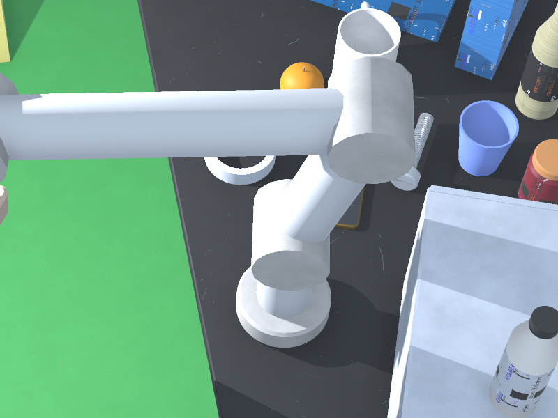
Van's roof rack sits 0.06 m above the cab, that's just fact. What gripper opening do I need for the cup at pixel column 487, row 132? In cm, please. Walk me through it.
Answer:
Depth ≈ 190.8 cm
Opposite edges: (459, 137), (514, 139)
Span in the image = sqrt((514 - 459)^2 + (139 - 137)^2) = 55 px
Focal length ≈ 1440 px
Actual span = depth * span in the image / focal length = 190.8 * 55 / 1440 = 7.3 cm
